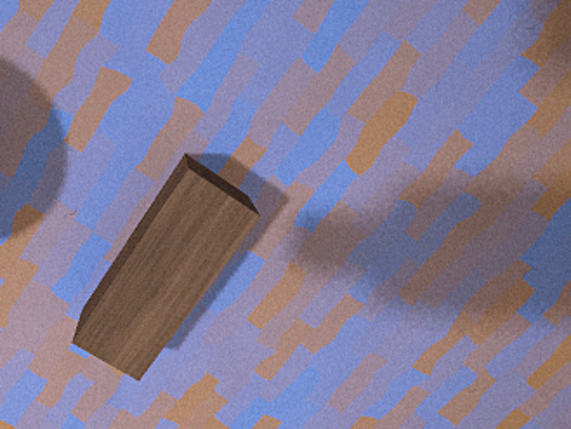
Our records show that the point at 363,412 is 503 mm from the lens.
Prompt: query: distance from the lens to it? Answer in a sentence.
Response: The distance from the camera to the point at 363,412 is 503 mm.

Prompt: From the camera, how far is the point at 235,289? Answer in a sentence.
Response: The z-distance from the camera to the point at 235,289 is 452 mm.

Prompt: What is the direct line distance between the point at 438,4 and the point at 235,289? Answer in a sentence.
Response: A straight line from the point at 438,4 to the point at 235,289 would be 230 mm long.

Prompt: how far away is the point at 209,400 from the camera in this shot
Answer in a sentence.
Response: The point at 209,400 has a depth from the camera of 472 mm.

